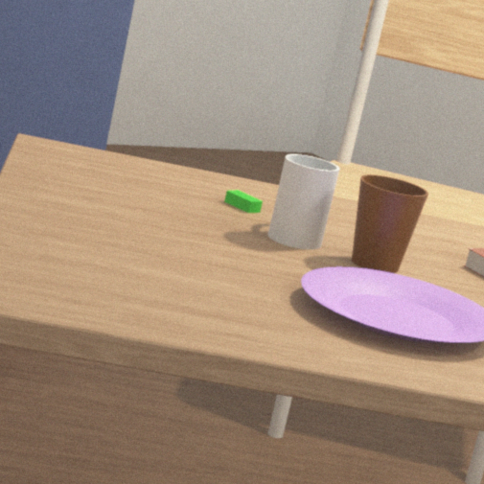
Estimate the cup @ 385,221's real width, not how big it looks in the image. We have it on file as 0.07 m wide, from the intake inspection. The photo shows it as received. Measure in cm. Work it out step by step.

Real span ≈ 7.0 cm (from the question)
So the width is 7.0 cm.
